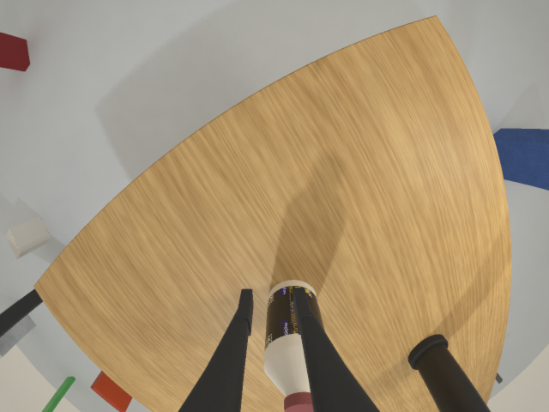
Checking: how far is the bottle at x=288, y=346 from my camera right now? 0.195 meters
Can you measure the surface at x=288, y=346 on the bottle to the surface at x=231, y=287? 0.144 meters
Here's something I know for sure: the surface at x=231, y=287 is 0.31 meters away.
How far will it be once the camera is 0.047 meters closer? 0.263 meters
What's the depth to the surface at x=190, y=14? 0.799 meters
